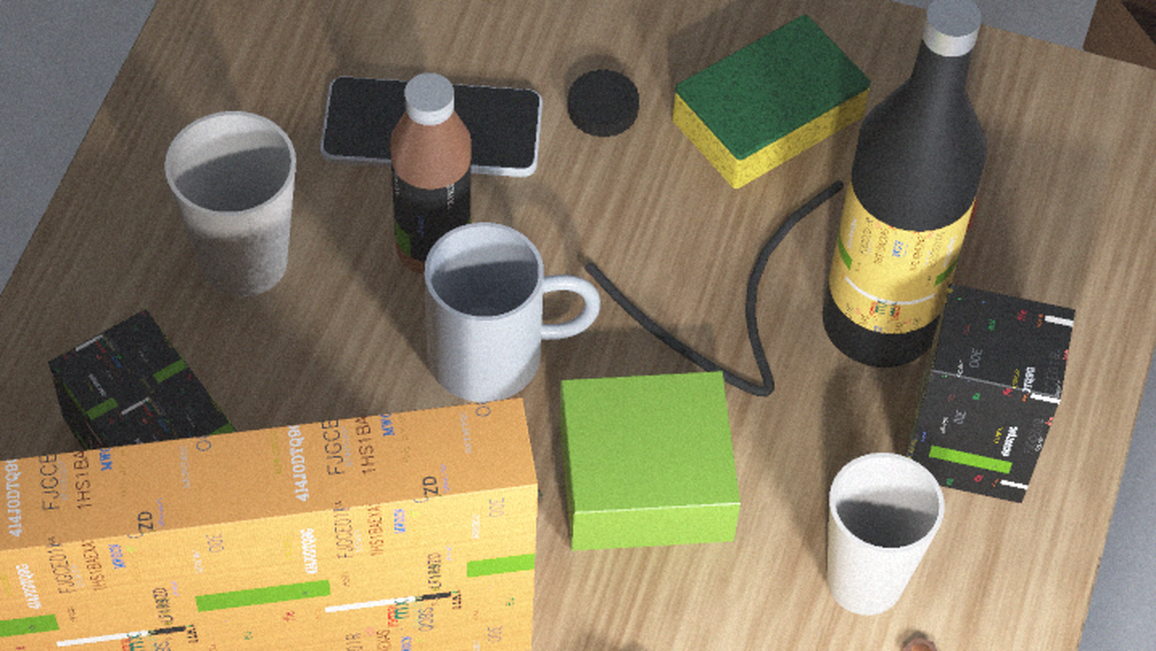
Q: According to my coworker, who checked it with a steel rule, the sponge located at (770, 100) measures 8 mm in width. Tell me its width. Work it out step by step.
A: 8 mm can't be right, so I'll go by the picture.
Depth ≈ 173.5 cm
Opposite edges: (742, 49), (801, 152)
Size in the image = √((801 − 742)² + (152 − 49)²) = 119 px
Focal length ≈ 2570 px
Real size = depth × size in the image ÷ focal length = 173.5 × 119 ÷ 2570 = 8.0 cm
